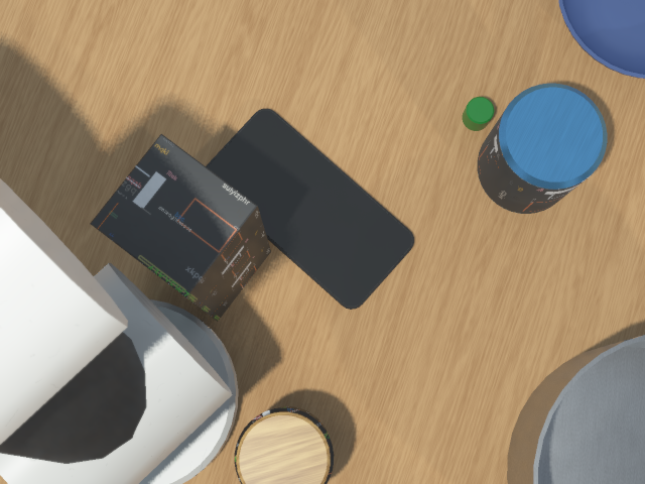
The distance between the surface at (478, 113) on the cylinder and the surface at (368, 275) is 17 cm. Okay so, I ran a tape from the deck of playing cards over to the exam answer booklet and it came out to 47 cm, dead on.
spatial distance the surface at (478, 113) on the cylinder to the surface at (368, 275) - 17 cm
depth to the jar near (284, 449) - 81 cm
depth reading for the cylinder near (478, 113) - 96 cm
